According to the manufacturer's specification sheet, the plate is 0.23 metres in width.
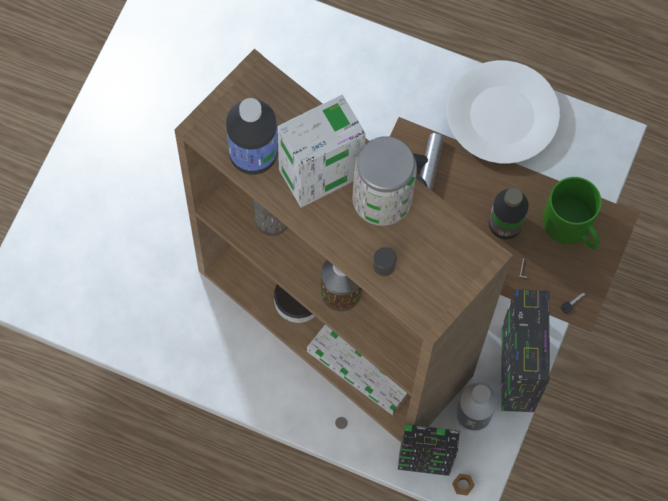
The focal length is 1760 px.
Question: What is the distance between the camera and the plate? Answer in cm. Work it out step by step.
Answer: Actual size ≈ 23.0 cm (as stated)
Edges: (447, 111), (559, 111)
Apparent size = 559 - 447 = 112 px
Distance = focal length · actual size / apparent size = 1760 · 23.0 / 112 = 361.4 cm
